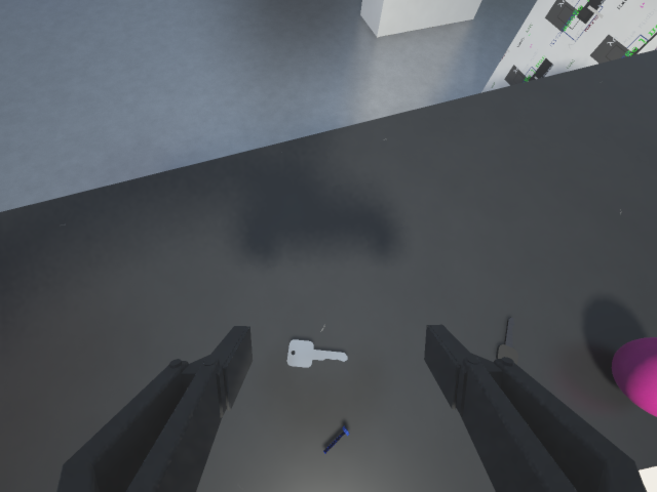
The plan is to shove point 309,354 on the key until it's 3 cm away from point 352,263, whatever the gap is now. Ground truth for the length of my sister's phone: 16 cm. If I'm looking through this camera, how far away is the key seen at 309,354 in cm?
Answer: 25 cm
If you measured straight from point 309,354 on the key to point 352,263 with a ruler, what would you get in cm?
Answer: 10.2 cm
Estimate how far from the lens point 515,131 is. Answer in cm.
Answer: 38.5 cm
